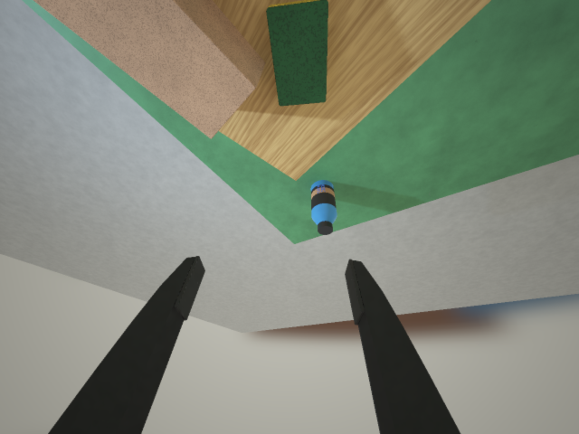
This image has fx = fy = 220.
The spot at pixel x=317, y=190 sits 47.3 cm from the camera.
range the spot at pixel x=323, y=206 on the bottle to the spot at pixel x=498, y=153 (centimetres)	34.9
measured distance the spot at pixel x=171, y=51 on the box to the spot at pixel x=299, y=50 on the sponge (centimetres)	15.5
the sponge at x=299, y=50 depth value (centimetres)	28.6
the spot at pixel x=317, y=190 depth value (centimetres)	47.3
